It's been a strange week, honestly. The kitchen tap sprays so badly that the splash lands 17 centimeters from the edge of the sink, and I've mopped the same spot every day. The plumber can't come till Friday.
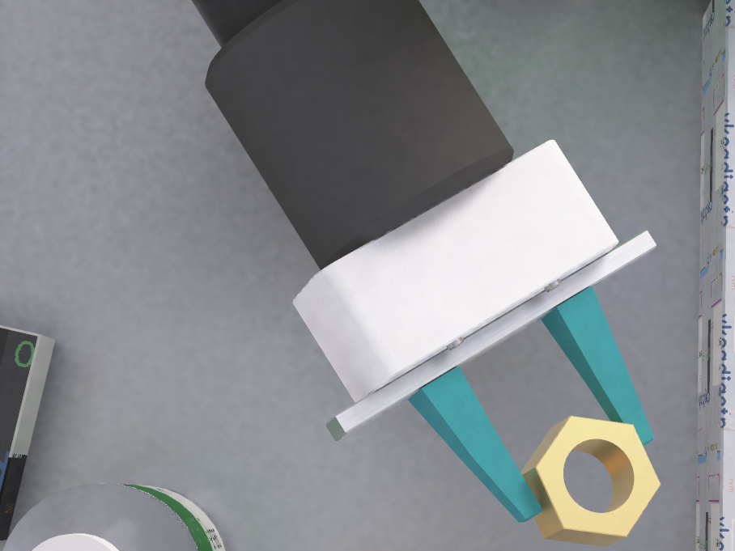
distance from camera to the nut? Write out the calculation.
Real span ≈ 3.3 cm
Endpoints: (539, 503), (646, 454)
Apparent span = √((646 - 539)² + (503 - 454)²) = 118 px
Focal length ≈ 2350 px
Depth = focal length × real span / apparent span = 2350 × 3.3 / 118 = 65.7 cm
